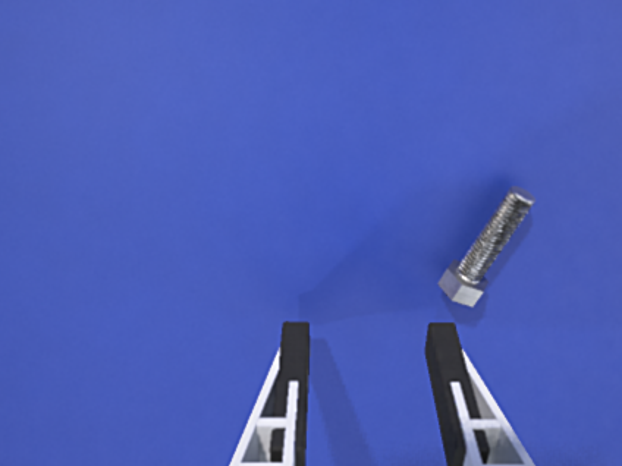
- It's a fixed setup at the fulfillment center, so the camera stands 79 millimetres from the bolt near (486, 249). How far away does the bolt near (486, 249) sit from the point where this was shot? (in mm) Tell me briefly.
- 79 millimetres, going by the figure you gave.
